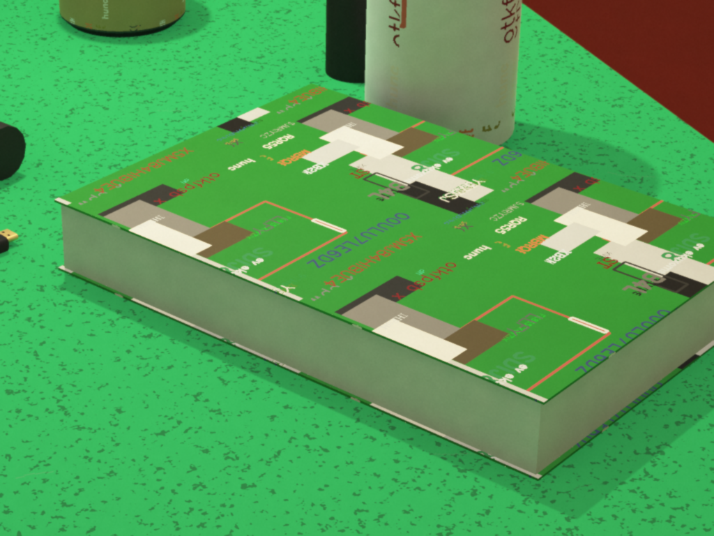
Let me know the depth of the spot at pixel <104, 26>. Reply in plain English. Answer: Estimated at 101.9 centimeters.
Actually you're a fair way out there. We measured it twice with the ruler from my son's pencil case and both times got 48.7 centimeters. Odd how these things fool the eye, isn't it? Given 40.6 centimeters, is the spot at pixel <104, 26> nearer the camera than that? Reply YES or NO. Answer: NO
